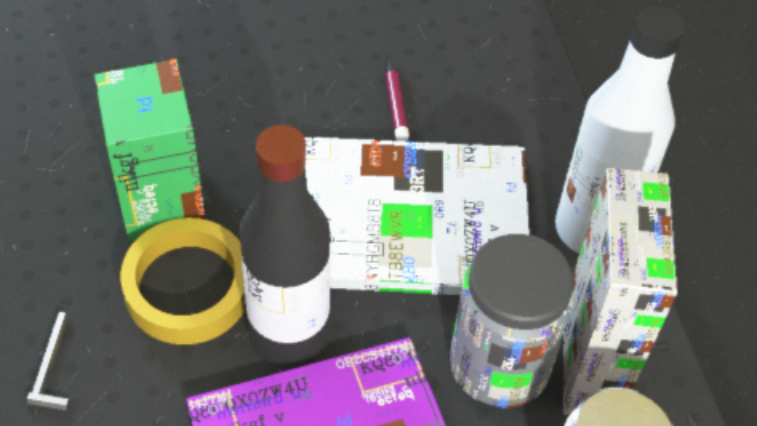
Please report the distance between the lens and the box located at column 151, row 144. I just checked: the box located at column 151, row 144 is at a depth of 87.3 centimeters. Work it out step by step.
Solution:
Depth ≈ 87.3 cm (given)
Answer: 87.3 cm
